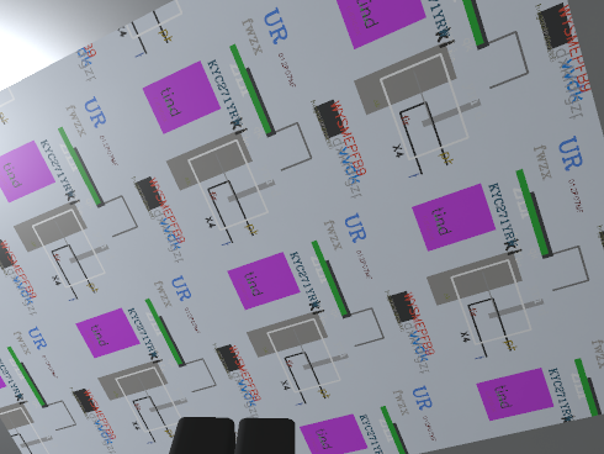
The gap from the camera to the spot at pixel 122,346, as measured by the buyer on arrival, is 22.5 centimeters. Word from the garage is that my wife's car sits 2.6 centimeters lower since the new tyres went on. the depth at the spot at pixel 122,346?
22.5 centimeters
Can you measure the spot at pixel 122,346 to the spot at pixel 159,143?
~9.6 centimeters
